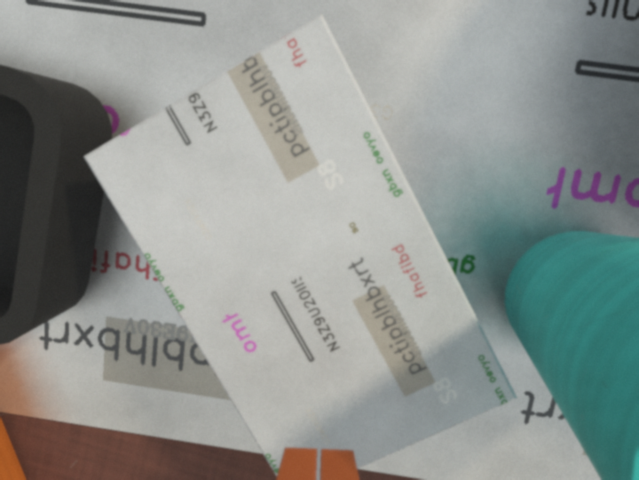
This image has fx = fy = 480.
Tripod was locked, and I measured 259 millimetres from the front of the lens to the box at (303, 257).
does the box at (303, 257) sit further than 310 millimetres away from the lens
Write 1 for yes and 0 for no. 0
